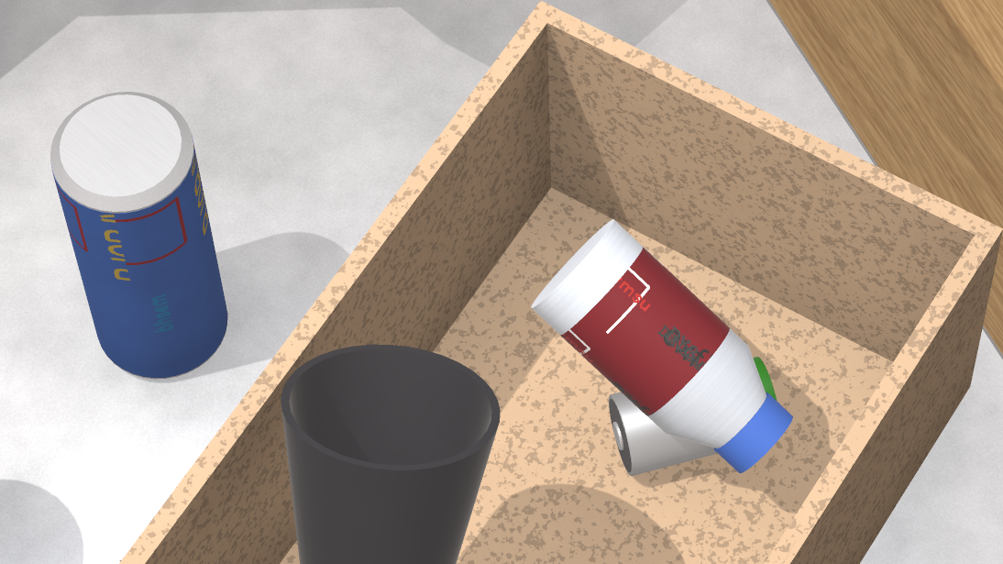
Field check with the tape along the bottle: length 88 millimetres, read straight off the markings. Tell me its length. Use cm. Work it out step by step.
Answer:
Actual size ≈ 8.8 cm, as given
Answer: 8.8 cm
